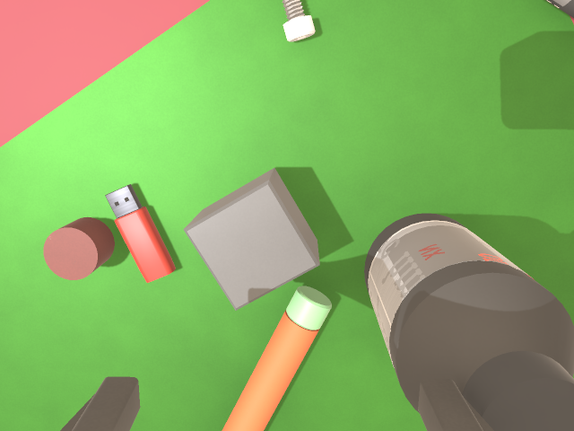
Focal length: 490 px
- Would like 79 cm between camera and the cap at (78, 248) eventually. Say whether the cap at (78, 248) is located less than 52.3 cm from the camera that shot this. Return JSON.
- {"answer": true}
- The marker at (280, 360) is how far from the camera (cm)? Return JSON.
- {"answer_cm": 22.9}
